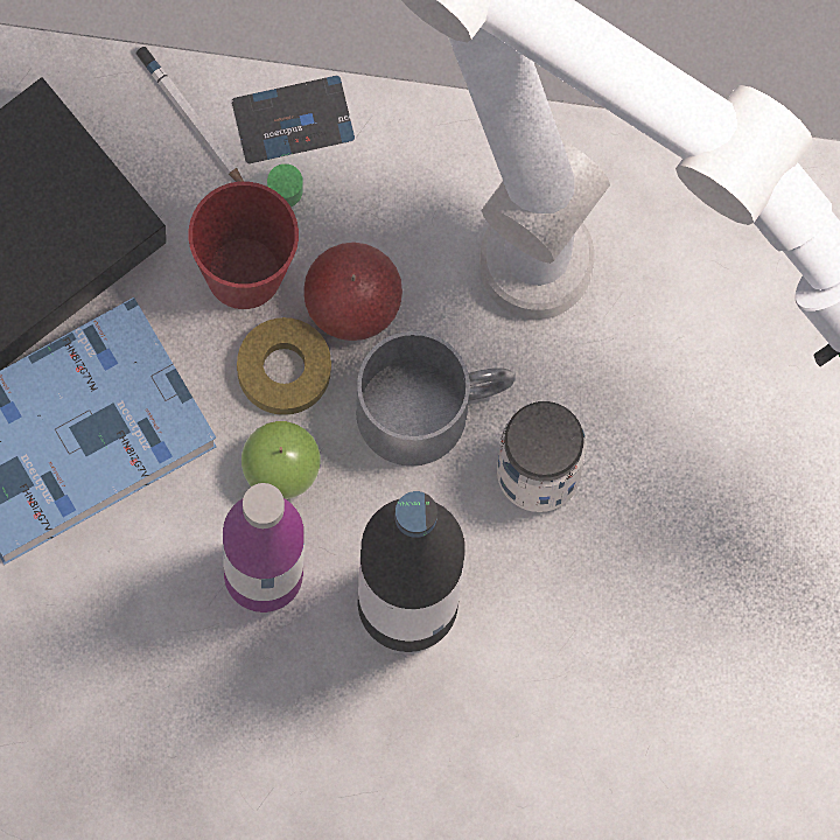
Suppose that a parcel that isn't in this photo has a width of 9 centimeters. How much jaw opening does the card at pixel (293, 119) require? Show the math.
Depth ≈ 530.1 cm
Edge pixels: (285, 86), (300, 152)
Span in the image = √((300 − 285)² + (152 − 86)²) = 68 px
Focal length ≈ 6910 px
Actual span = depth × span in the image ÷ focal length = 530.1 × 68 ÷ 6910 = 5.2 cm
